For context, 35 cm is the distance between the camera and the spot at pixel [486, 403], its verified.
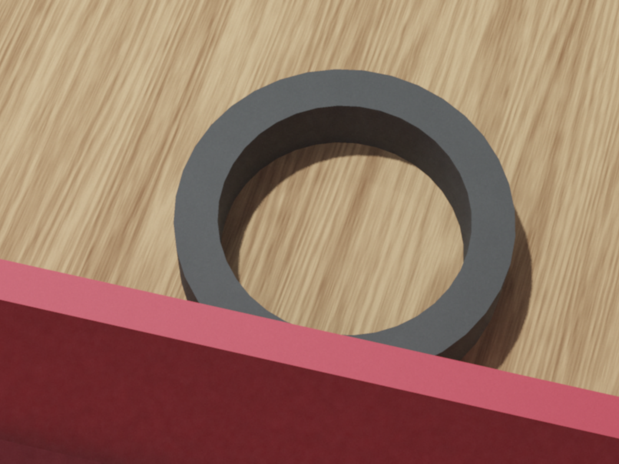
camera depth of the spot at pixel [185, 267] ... 46.8 cm
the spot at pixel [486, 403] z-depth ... 35 cm
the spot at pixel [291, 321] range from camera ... 48.7 cm
